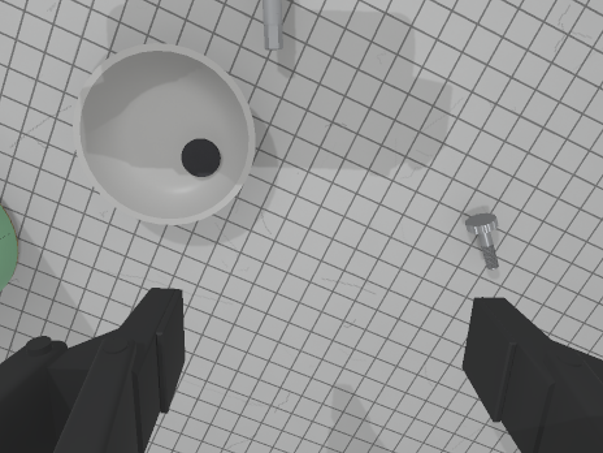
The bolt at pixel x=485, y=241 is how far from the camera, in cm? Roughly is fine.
22 cm

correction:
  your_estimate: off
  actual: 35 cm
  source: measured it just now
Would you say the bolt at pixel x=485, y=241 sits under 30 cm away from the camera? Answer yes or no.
no

